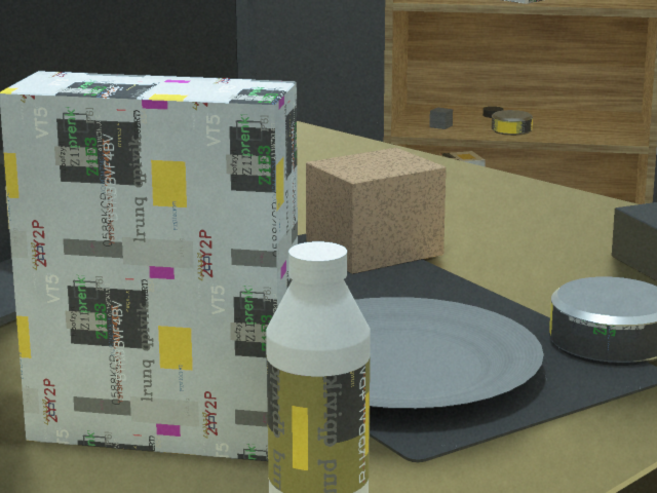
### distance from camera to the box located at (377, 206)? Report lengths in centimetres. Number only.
111.1

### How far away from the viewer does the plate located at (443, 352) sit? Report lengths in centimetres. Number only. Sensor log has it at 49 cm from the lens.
49

